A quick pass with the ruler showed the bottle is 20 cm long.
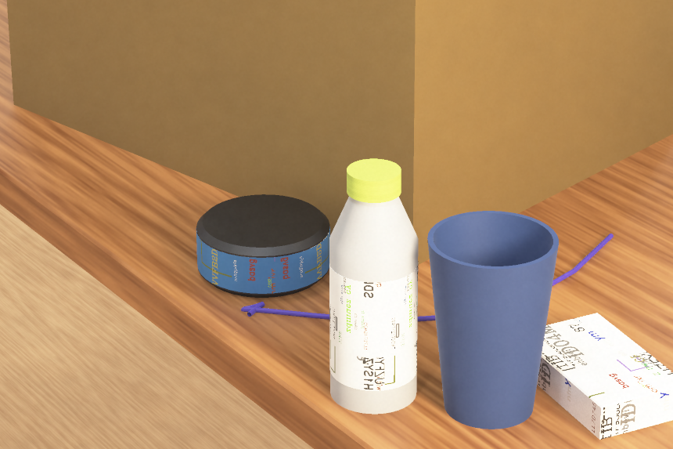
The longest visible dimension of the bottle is 20 cm.
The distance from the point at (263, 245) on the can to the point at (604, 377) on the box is 32.8 cm.
